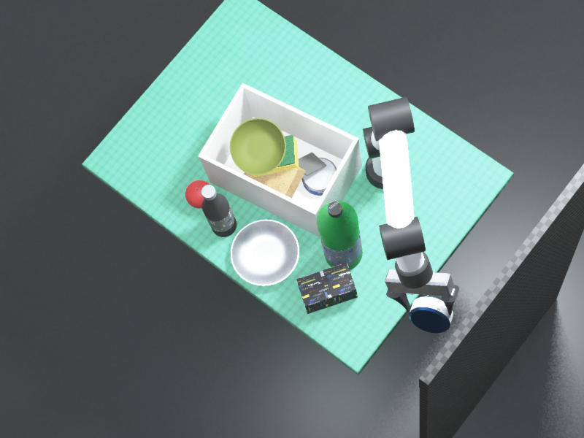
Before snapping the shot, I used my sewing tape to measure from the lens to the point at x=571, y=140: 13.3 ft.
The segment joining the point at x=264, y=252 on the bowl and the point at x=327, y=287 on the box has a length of 0.7 ft.
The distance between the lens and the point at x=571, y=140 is 13.3 ft.
